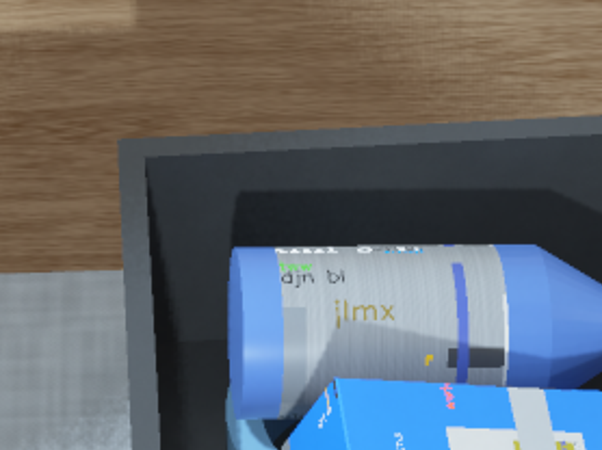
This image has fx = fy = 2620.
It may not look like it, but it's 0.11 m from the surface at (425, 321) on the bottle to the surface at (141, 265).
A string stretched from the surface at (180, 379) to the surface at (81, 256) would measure 0.539 m.
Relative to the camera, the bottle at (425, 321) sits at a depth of 0.988 m.
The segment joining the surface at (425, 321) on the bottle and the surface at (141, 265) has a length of 0.11 m.
